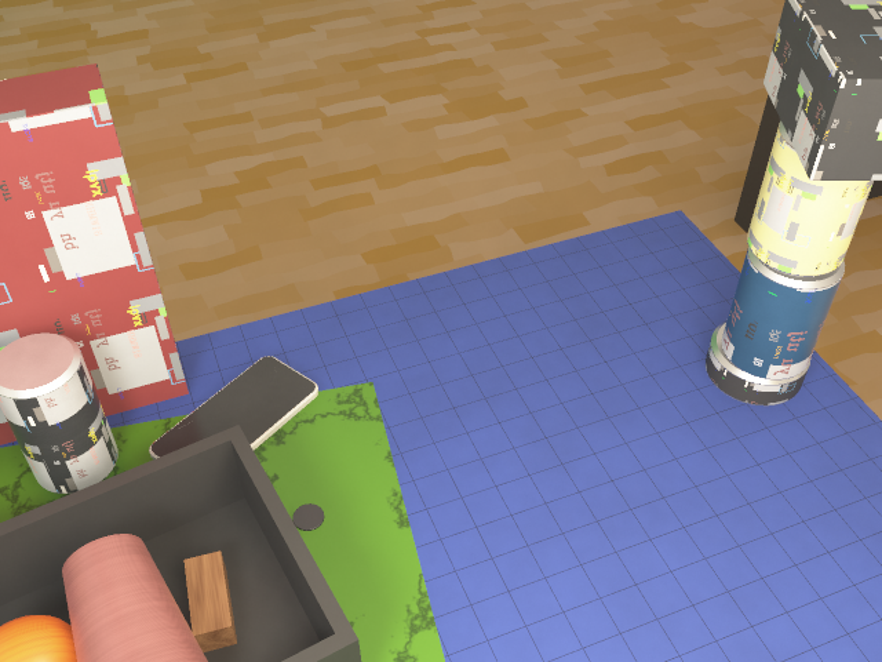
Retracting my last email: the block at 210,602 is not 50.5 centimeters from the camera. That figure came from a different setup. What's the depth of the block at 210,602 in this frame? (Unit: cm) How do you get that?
Physical size ≈ 2.7 cm
Opposite edges: (189, 604), (229, 598)
Size in the image = √((229 - 189)² + (604 - 598)²) = 40 px
Focal length ≈ 940 px
Depth = focal length · physical size / size in the image = 940 · 2.7 / 40 = 63.5 cm
